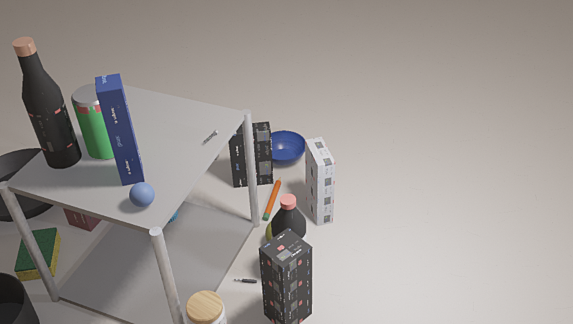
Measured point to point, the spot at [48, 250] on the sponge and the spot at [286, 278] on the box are 21.8 inches apart.
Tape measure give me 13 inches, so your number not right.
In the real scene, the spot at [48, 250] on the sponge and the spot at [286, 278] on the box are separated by 13 inches, point to point.
